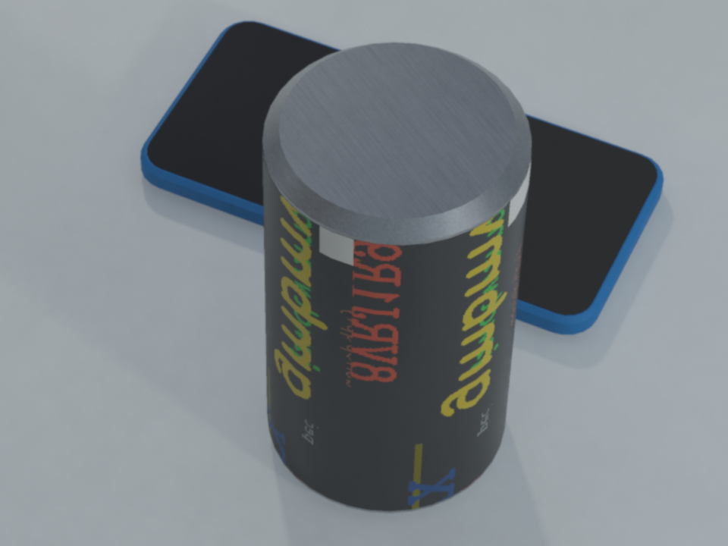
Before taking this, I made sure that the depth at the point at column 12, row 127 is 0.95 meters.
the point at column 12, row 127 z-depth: 0.95 meters
